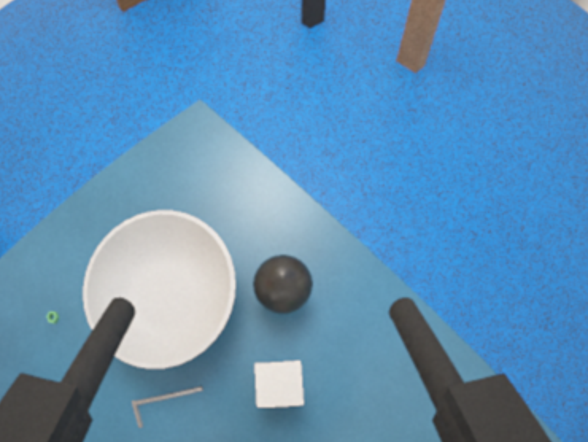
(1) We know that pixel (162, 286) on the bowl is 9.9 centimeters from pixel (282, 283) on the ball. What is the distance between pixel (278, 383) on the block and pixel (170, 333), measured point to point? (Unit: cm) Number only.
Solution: 9
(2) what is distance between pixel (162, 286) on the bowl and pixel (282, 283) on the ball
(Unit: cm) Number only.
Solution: 9.9
